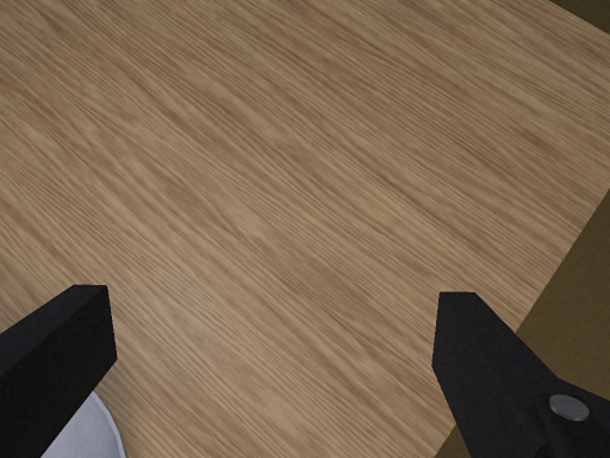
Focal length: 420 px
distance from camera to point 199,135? 447 mm
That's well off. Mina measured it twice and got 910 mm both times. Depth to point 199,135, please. 910 mm
